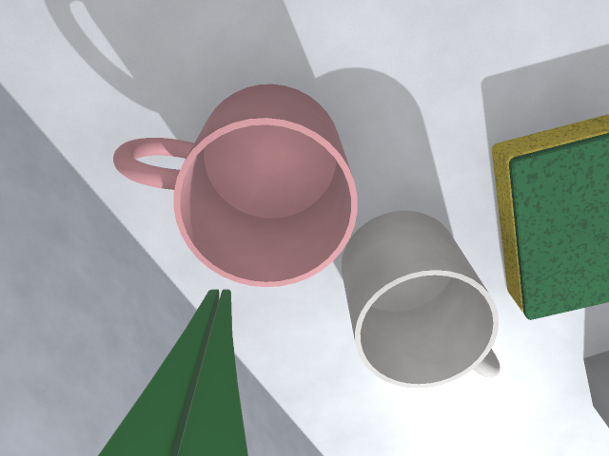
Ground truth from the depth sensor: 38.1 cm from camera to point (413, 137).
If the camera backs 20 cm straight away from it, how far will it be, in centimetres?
58.1 cm
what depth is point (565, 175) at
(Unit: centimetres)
35.3 cm
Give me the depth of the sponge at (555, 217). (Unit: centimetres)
36.6 cm
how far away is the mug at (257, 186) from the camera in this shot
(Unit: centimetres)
38.8 cm
